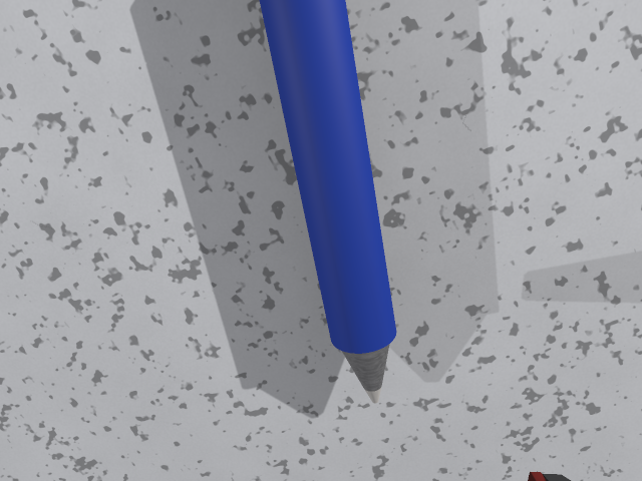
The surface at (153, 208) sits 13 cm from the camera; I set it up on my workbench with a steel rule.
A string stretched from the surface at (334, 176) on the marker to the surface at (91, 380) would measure 10.5 cm.
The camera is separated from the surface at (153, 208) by 13 cm.
